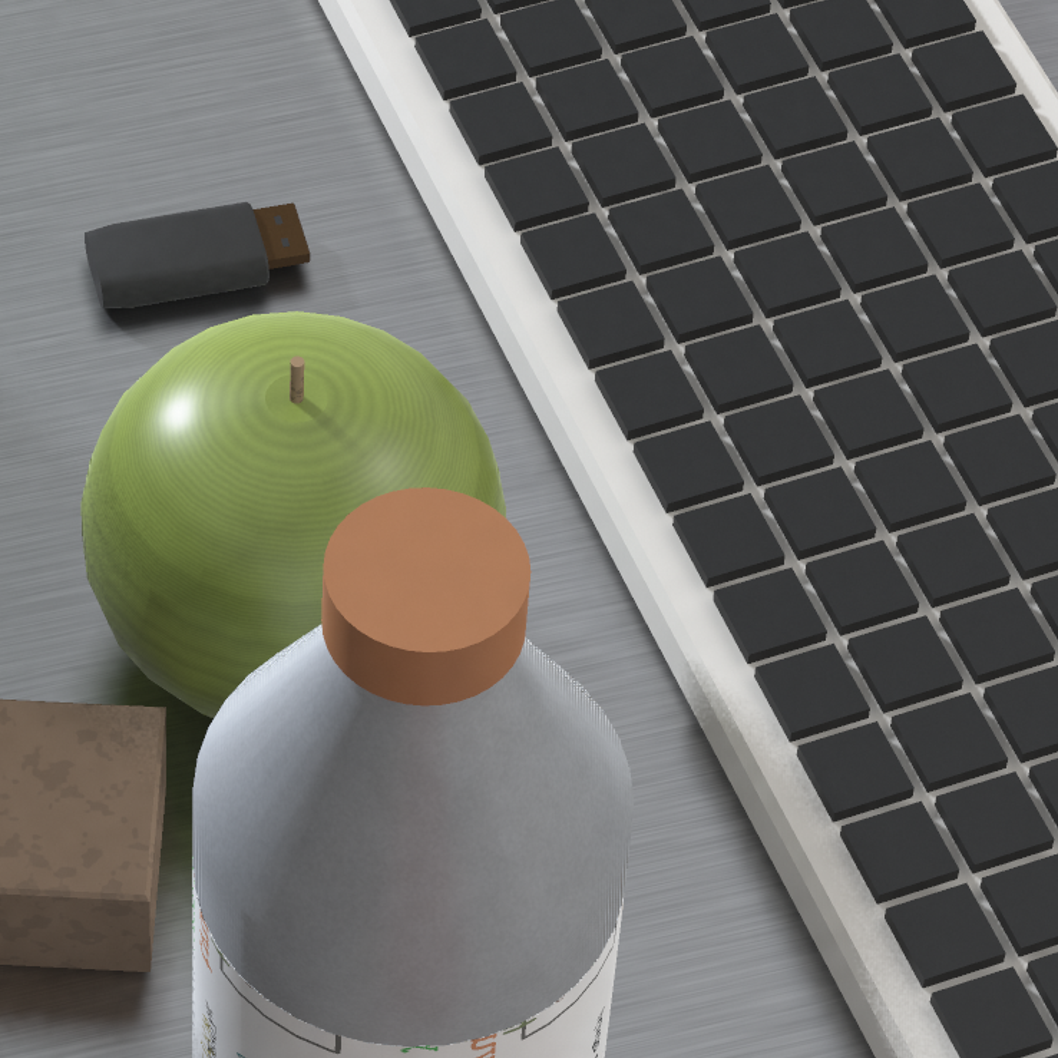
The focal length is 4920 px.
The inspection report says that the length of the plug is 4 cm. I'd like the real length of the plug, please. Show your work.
Actual size = 4.0 cm (from the question)
No estimate is needed, so the answer is 4.0 cm.
